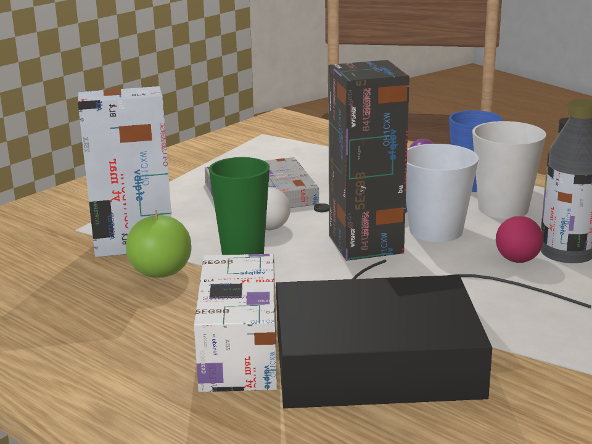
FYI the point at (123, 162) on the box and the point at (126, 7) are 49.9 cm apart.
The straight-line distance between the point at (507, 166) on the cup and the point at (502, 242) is 15 cm.
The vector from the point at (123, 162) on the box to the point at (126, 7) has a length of 49.9 cm.
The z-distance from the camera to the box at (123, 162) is 125.8 cm.
